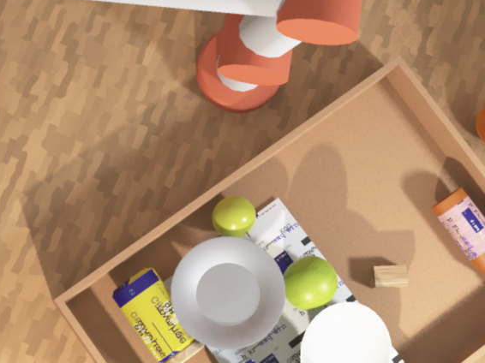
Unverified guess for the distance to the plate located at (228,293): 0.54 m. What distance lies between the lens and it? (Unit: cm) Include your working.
Physical span ≈ 15.5 cm
Edge pixels: (170, 292), (284, 292)
Span in the image = 284 − 170 = 114 px
Focal length ≈ 1320 px
Distance = focal length × physical span / span in the image = 1320 × 15.5 / 114 = 179.5 cm
